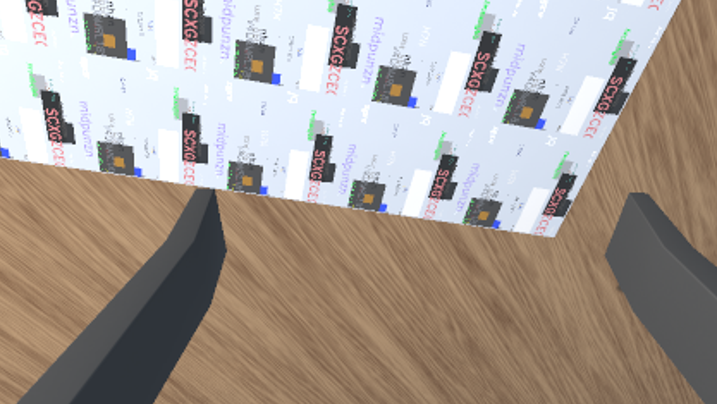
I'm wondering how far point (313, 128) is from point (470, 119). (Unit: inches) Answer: 2.9 inches
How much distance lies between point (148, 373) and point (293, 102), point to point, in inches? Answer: 6.2 inches
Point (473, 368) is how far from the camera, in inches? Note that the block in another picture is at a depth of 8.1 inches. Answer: 14.5 inches
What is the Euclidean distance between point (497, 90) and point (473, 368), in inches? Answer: 8.2 inches
